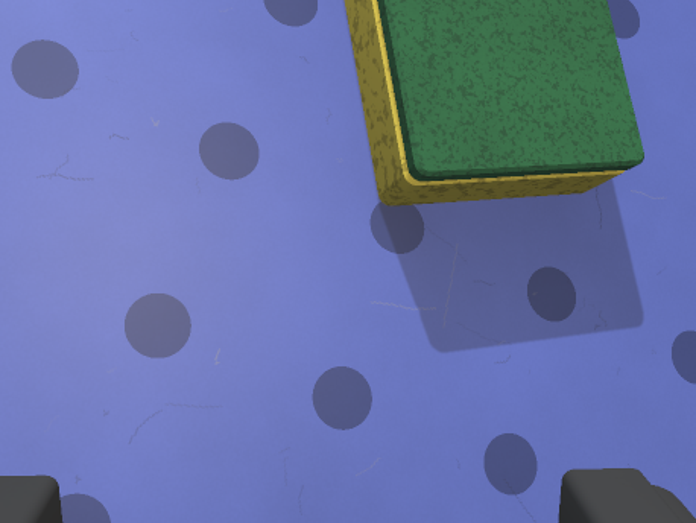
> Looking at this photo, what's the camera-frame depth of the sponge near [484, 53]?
21 cm
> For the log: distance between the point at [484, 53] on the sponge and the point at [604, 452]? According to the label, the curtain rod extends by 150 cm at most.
12 cm
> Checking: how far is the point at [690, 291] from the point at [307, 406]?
13 cm
